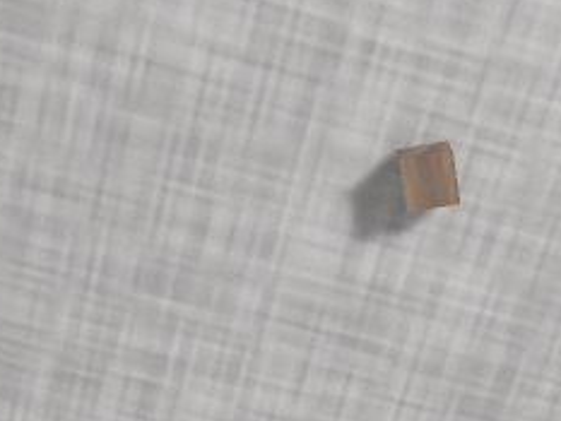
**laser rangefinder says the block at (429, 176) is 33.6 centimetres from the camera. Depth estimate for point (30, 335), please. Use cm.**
38.2

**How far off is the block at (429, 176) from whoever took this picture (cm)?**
33.6

